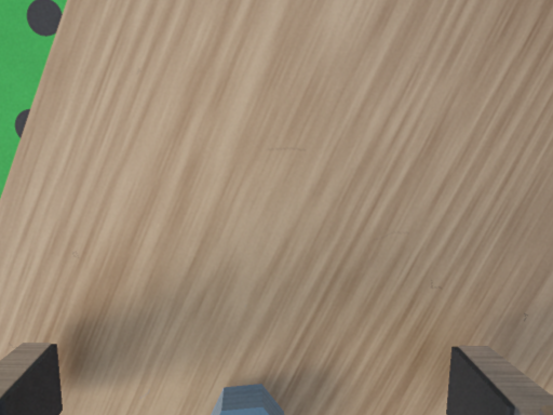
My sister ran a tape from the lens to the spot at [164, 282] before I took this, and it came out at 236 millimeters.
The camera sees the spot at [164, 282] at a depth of 236 millimeters.
